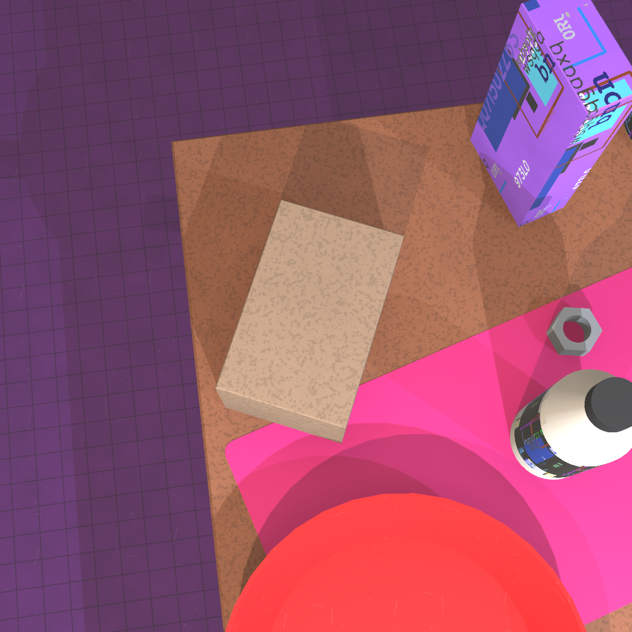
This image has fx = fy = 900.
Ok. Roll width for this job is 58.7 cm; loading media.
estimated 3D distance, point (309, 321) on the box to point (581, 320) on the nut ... 21.3 cm
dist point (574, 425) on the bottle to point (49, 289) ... 112.7 cm
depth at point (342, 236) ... 61.3 cm
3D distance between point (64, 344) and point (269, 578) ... 95.4 cm
